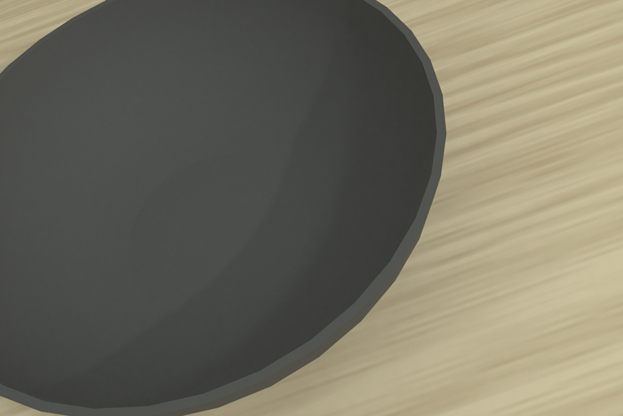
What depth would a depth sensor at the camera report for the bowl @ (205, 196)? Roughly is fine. Roughly 0.3 metres
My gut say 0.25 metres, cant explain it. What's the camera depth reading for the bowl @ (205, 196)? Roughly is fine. Roughly 0.3 metres
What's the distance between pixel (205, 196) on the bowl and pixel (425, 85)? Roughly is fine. Roughly 0.11 metres
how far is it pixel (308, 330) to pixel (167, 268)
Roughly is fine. Roughly 0.07 metres
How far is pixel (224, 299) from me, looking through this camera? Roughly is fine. Roughly 0.27 metres
